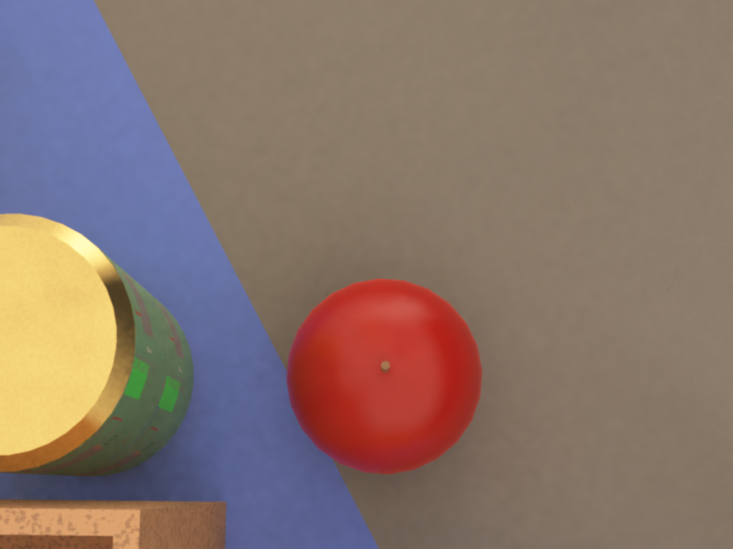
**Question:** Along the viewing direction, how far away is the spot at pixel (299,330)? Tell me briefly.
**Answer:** About 42 cm.

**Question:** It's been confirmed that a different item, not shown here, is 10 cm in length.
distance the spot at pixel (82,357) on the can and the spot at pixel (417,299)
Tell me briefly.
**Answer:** roughly 12 cm

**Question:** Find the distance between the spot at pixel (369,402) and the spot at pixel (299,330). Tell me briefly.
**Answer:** It's about 4 cm.

